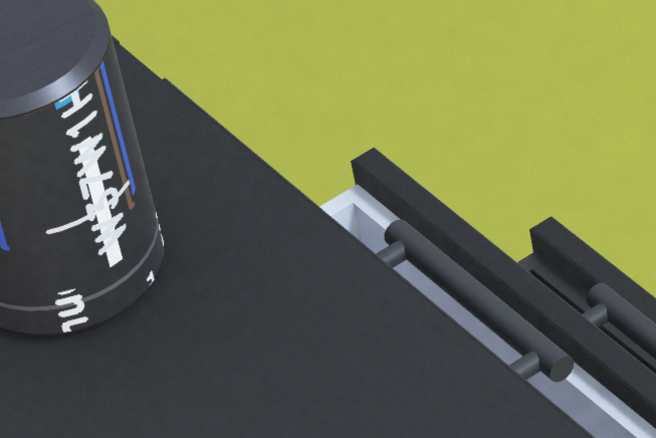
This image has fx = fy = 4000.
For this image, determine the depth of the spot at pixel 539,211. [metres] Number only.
2.13
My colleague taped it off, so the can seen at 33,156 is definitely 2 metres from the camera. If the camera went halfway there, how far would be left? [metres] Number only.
1
